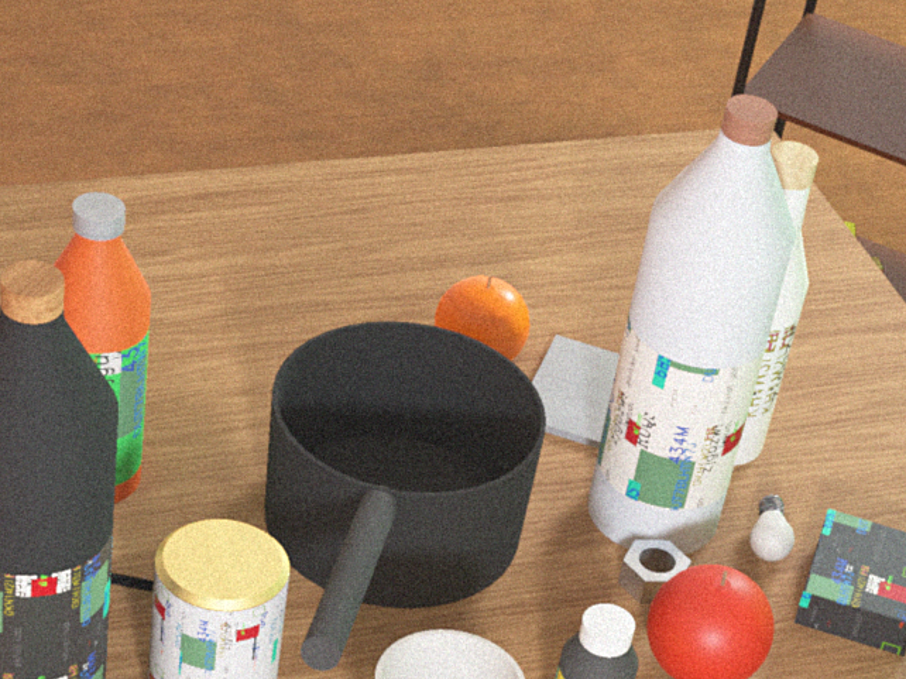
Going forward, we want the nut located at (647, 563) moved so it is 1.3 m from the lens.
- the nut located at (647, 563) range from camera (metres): 1.57
